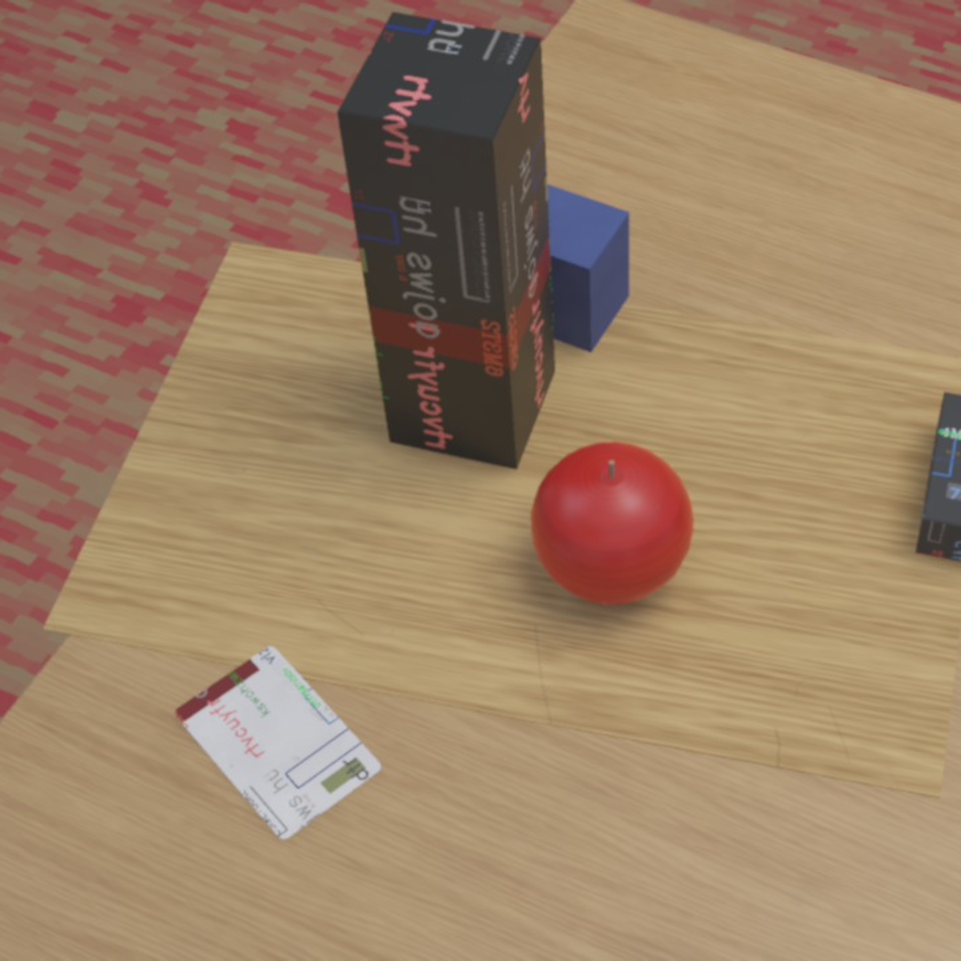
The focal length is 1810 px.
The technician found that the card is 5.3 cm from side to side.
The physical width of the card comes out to 5.3 cm.
